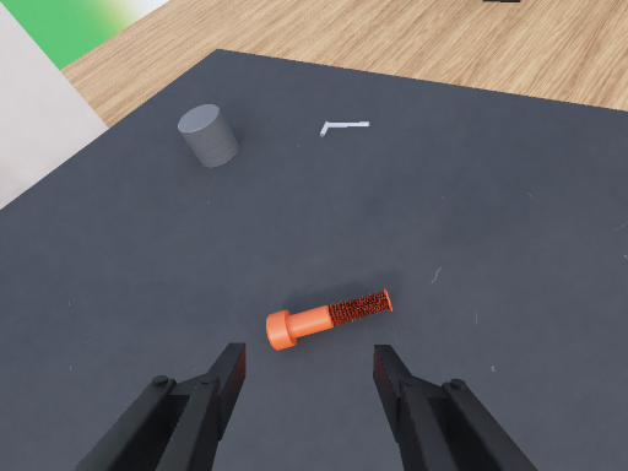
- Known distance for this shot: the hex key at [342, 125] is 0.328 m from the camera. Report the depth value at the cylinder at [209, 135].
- 0.321 m
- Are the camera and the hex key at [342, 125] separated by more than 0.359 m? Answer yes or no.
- no
